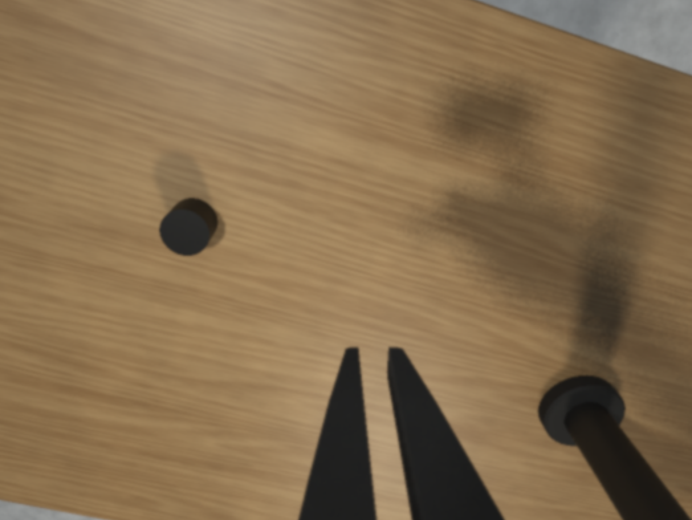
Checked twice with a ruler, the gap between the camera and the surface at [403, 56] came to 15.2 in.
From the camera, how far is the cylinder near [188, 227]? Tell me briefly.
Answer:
Depth: 15.9 in.
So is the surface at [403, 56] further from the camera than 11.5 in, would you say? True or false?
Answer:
true
